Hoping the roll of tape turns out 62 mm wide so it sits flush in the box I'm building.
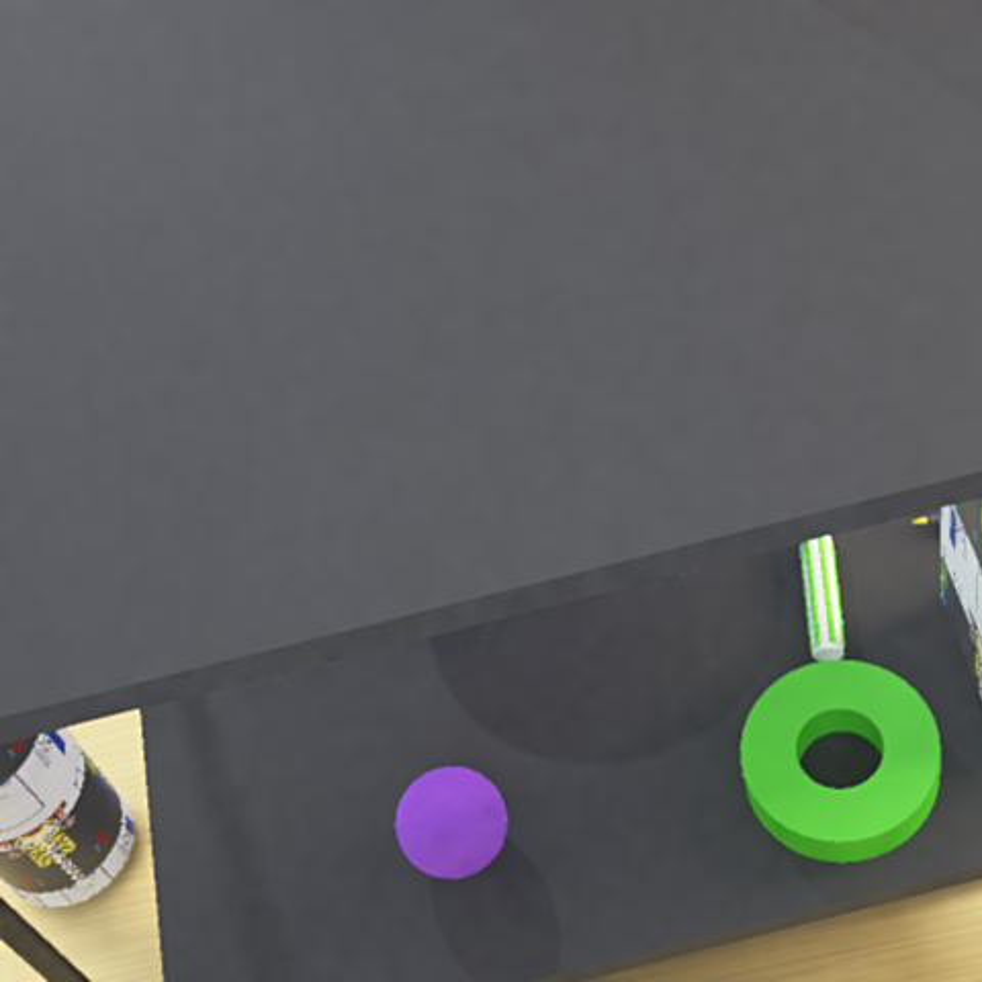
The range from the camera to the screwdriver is 763 mm.
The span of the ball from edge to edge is 38 mm.
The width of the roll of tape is 70 mm.
